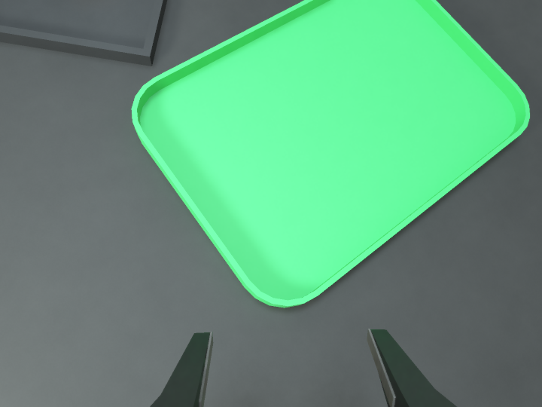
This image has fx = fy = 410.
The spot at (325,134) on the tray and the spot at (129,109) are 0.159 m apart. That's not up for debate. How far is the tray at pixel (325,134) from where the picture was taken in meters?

Roughly 0.336 m

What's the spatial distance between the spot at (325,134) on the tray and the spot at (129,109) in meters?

0.159 m

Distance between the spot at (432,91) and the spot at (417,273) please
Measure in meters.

Roughly 0.165 m

